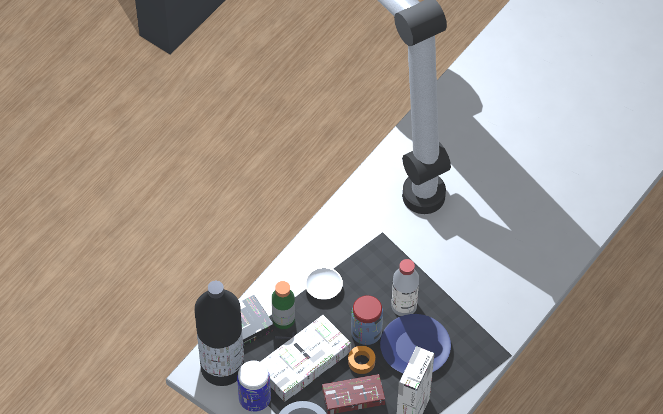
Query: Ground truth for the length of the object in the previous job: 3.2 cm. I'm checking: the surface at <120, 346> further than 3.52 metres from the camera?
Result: yep
